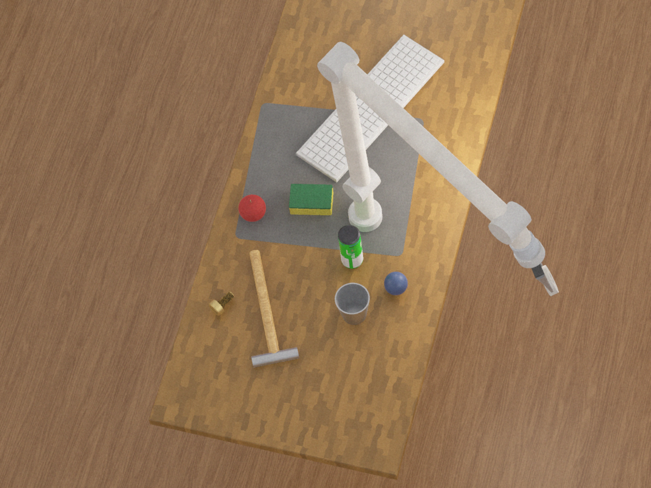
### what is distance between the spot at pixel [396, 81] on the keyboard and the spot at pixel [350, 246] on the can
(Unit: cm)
Around 54 cm.

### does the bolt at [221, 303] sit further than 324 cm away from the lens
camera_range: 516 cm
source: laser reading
Yes.

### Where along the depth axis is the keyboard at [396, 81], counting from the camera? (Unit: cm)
The depth is 544 cm.

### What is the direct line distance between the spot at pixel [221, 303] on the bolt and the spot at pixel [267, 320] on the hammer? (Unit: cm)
13 cm

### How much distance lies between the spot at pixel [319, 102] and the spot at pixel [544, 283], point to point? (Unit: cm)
103 cm

